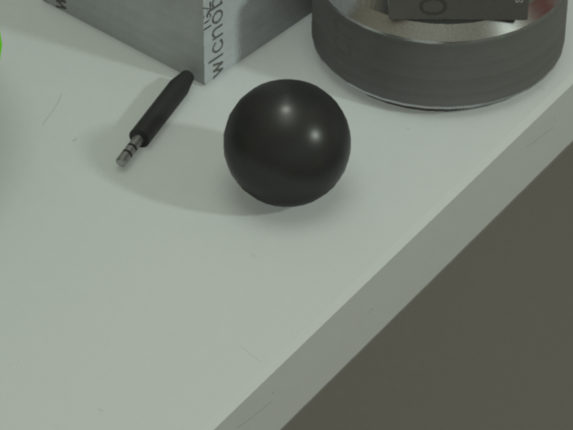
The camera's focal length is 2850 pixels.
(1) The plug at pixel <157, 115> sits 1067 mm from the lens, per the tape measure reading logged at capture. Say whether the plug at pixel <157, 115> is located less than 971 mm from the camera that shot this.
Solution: no
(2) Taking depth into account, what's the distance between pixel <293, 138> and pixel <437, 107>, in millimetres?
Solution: ~89 mm
